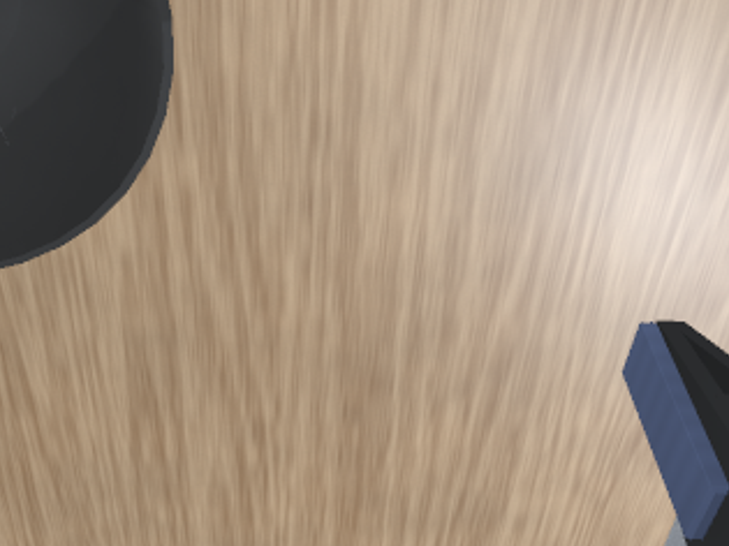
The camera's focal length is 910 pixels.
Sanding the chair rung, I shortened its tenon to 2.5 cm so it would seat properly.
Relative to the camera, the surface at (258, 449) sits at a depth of 44 cm.
